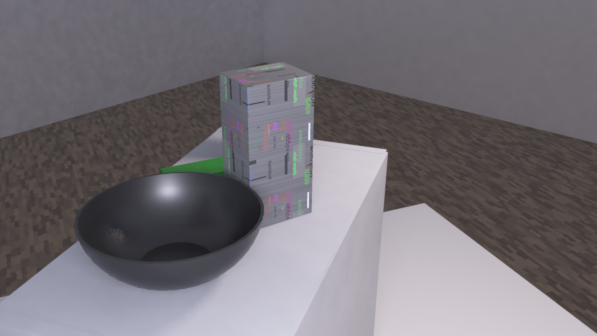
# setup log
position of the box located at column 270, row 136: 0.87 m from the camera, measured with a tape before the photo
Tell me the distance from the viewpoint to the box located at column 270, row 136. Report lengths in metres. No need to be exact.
0.87 m

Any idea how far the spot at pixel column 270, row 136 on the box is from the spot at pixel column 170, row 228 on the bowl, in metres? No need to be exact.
0.2 m

